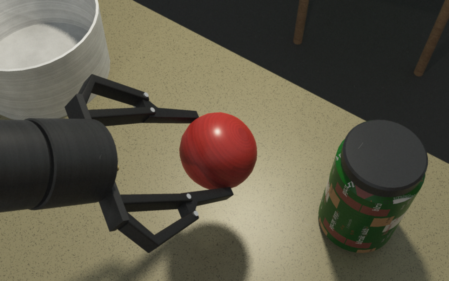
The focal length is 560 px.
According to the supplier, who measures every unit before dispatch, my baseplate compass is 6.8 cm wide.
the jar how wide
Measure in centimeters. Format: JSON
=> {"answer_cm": 7.8}
